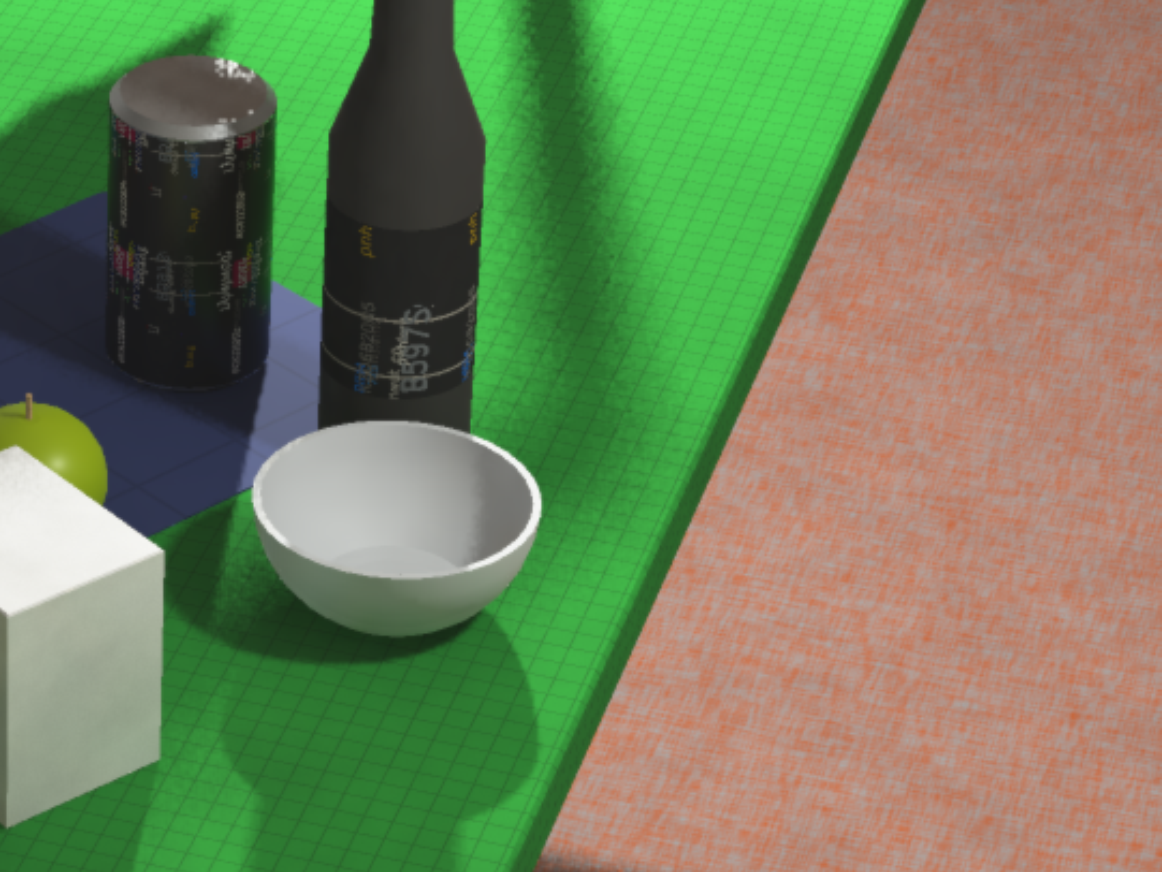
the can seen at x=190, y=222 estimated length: 13 cm
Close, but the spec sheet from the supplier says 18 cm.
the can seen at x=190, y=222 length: 18 cm
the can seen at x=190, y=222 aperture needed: 9 cm
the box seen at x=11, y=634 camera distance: 252 cm
